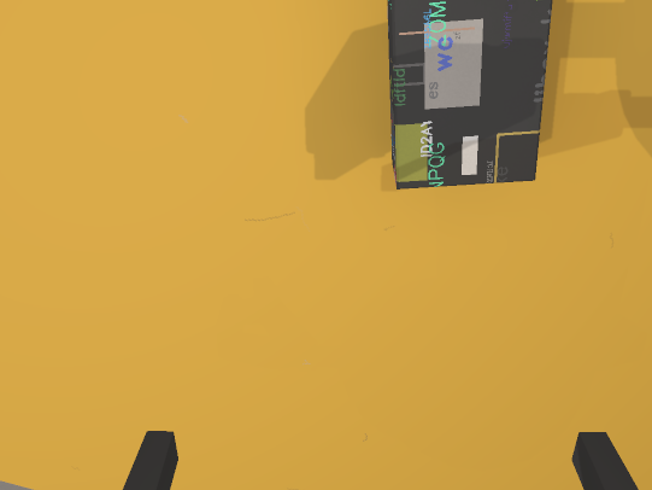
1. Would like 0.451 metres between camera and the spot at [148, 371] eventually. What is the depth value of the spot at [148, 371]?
Roughly 0.305 metres
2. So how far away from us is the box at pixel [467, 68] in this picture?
Roughly 0.202 metres
